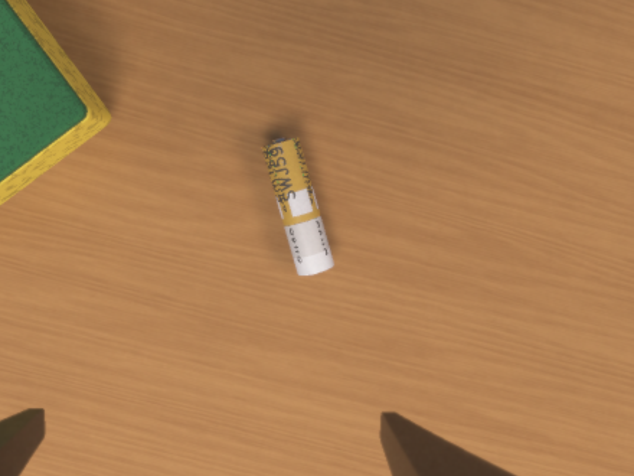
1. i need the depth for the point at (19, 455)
112mm
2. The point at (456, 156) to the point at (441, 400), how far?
98mm
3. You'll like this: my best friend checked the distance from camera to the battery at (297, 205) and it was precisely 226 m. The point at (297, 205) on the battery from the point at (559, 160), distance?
104mm
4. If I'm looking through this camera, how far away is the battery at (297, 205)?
About 226mm, going by the photo. Is 226 m a typo?
